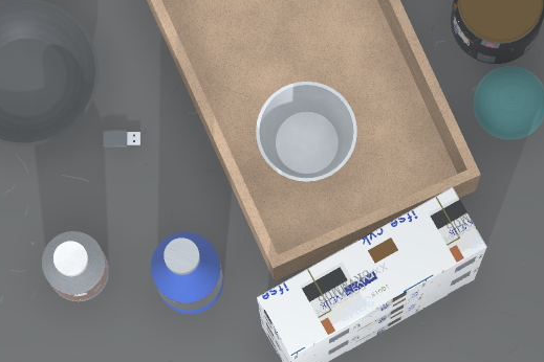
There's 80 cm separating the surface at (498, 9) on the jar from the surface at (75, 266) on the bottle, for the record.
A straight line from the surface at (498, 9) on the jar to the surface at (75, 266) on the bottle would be 80 cm long.
